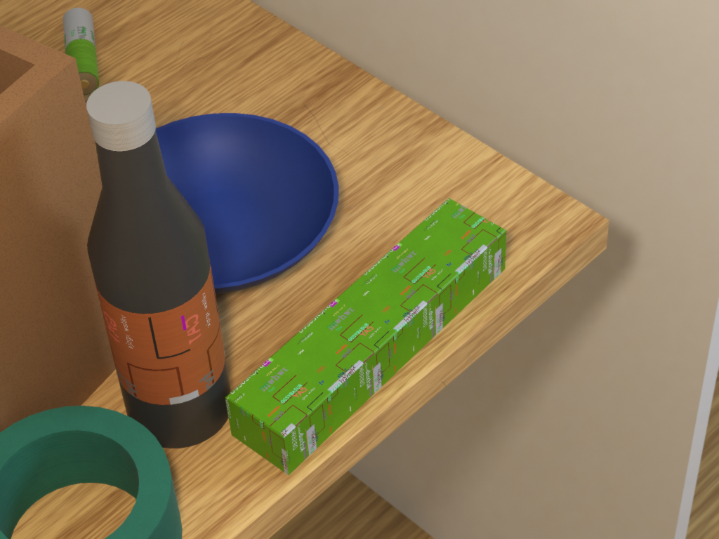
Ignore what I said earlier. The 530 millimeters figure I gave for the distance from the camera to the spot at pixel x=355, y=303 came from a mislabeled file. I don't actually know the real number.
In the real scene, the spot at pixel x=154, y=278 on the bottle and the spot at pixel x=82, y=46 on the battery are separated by 357 millimeters, point to point.
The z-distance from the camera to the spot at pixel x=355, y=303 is 929 millimeters.
